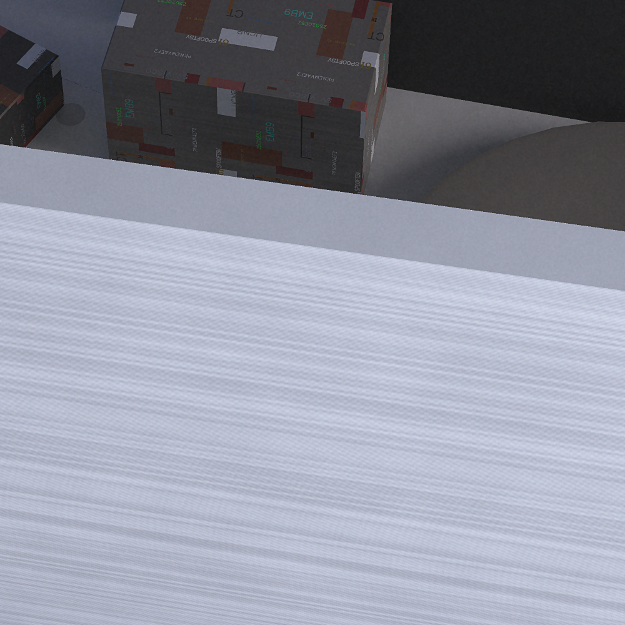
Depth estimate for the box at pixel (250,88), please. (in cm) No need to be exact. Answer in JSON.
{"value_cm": 110}
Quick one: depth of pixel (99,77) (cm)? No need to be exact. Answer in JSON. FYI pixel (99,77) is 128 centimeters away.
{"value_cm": 128}
